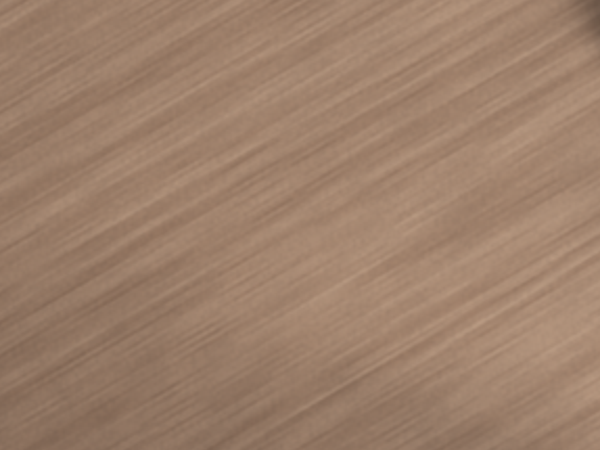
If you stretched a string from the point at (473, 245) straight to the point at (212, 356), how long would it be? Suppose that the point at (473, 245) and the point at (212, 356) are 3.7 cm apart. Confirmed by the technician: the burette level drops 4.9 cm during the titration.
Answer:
3.7 cm
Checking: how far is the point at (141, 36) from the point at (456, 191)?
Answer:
4.6 cm
